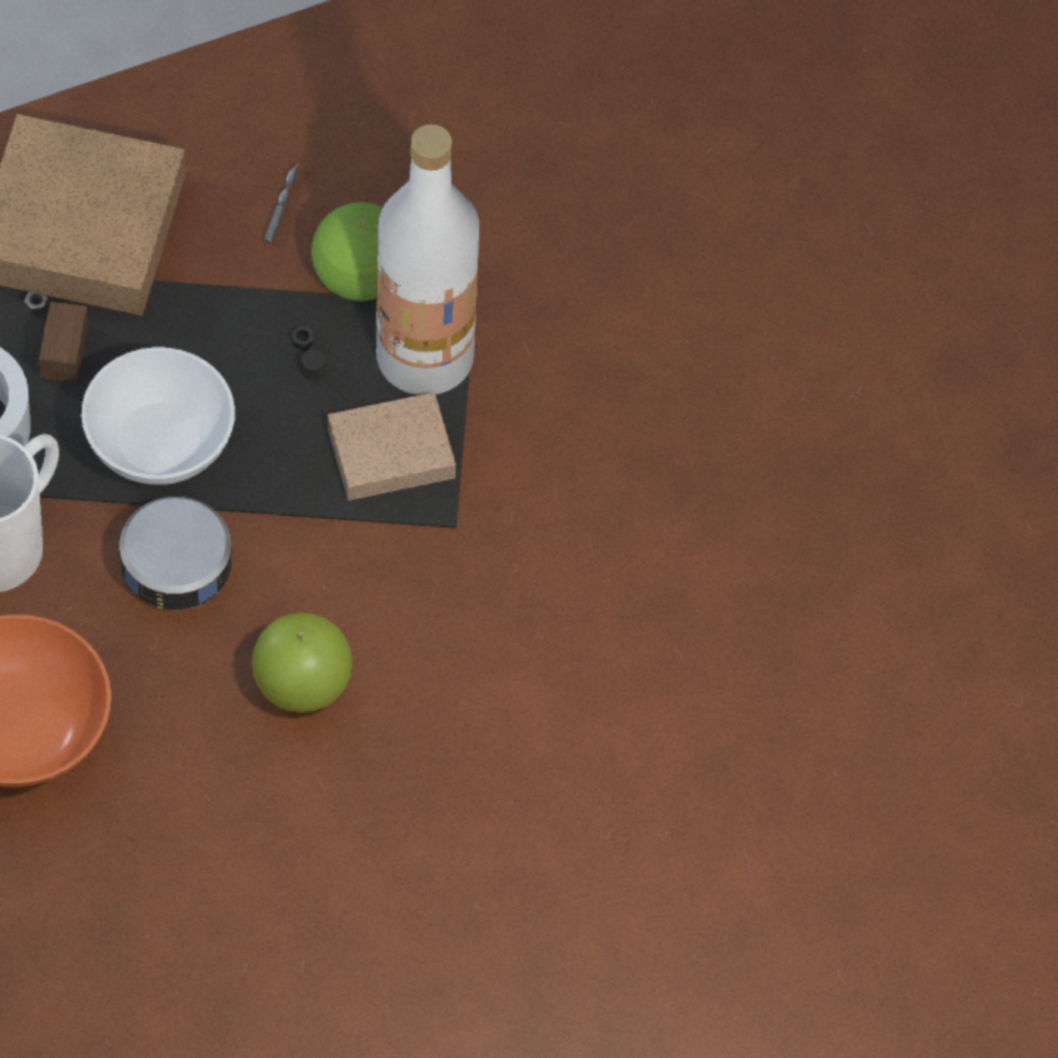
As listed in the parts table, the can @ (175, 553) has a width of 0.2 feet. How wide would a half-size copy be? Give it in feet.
0.1
